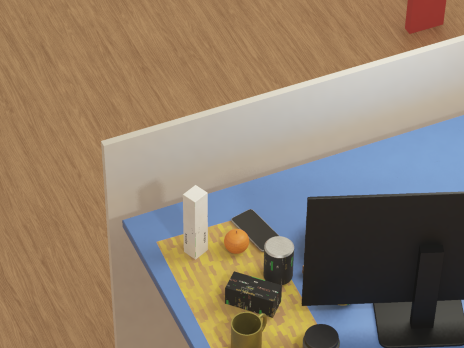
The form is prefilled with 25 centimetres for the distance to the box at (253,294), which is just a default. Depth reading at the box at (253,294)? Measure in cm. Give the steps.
Physical span ≈ 8.2 cm
Edges: (248, 310), (258, 278)
Span in the image = √((258 - 248)² + (310 - 278)²) = 34 px
Focal length ≈ 1680 px
Distance = focal length · physical span / span in the image = 1680 · 8.2 / 34 = 405.2 cm
